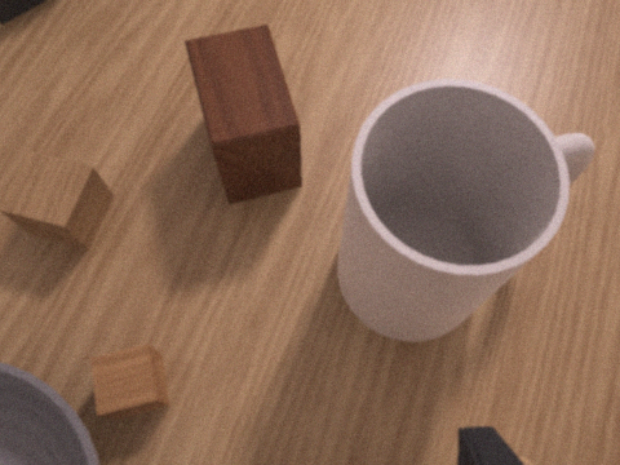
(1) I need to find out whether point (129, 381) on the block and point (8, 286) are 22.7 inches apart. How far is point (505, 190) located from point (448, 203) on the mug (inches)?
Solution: The Euclidean distance from point (448, 203) on the mug to point (505, 190) measures 1.9 inches.
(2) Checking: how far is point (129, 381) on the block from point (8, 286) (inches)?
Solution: Between point (129, 381) on the block and point (8, 286), the distance is 3.5 inches.
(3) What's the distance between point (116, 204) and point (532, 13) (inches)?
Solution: A string stretched from point (116, 204) to point (532, 13) would measure 10.6 inches.
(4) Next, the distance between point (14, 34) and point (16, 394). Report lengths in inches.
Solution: The distance from point (14, 34) to point (16, 394) is 8.2 inches.
